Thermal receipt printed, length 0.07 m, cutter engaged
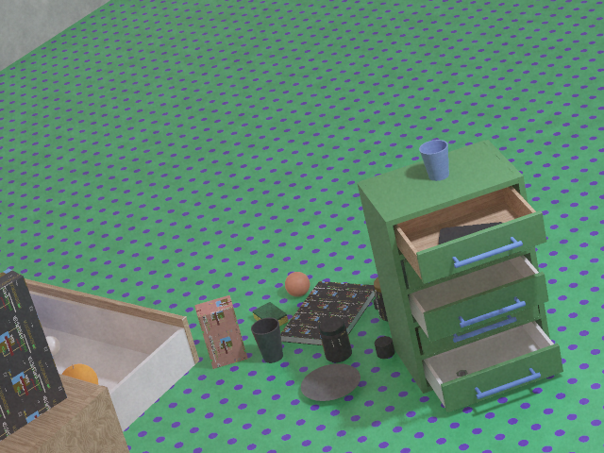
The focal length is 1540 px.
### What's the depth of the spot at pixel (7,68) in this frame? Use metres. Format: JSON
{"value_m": 5.97}

